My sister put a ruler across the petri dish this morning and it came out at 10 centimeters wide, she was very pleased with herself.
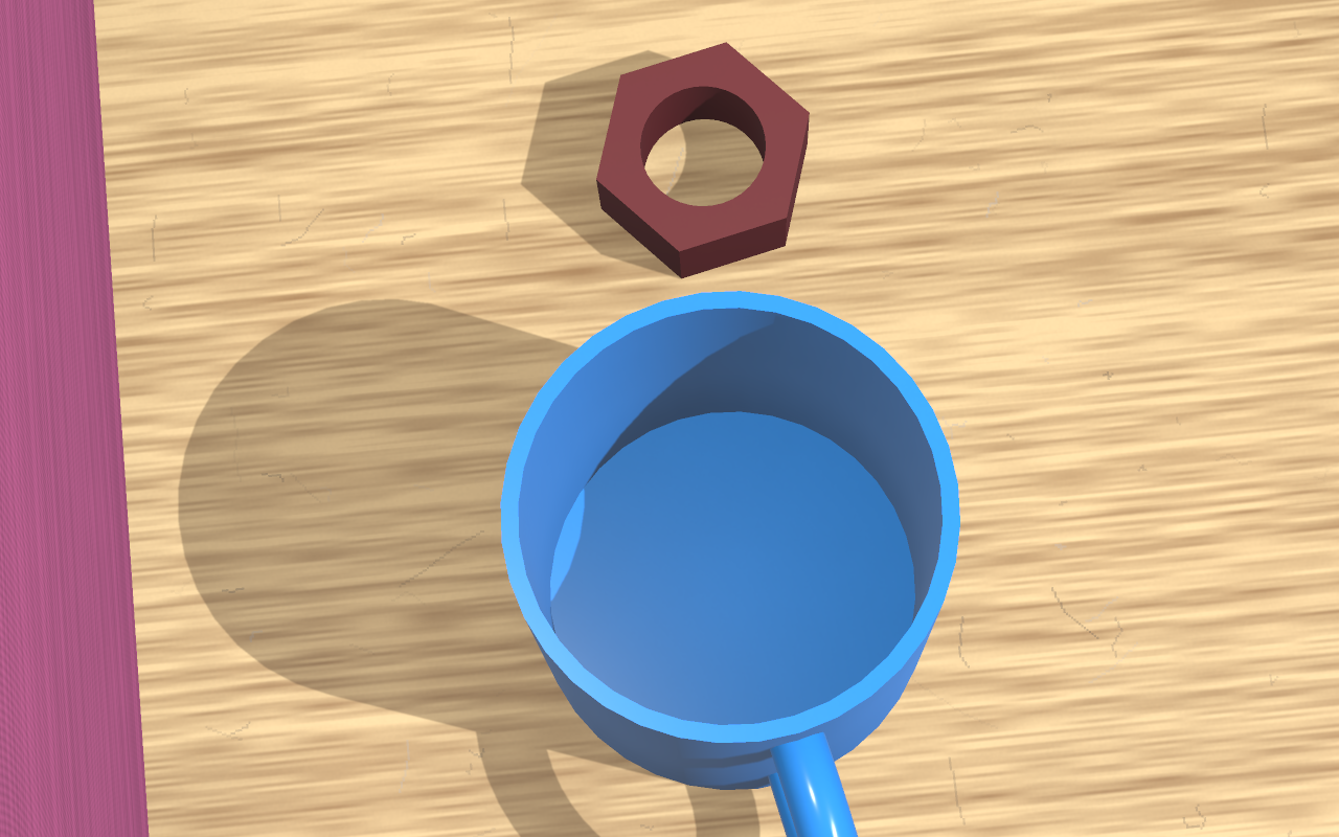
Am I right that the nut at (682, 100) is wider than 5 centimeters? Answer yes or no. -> No.
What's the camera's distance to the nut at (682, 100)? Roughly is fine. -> 57 centimeters.
